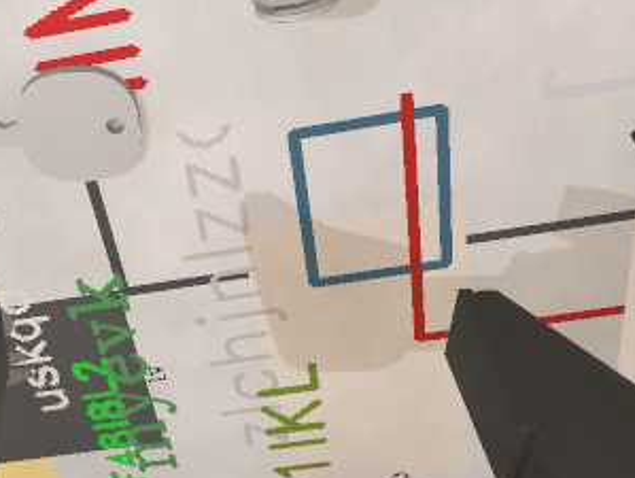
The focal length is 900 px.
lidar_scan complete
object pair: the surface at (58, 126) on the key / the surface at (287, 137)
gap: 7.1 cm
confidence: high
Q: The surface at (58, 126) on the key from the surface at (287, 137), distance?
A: 7.1 cm
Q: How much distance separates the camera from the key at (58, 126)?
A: about 26.4 cm
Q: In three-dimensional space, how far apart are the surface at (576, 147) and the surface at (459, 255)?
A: about 5.1 cm
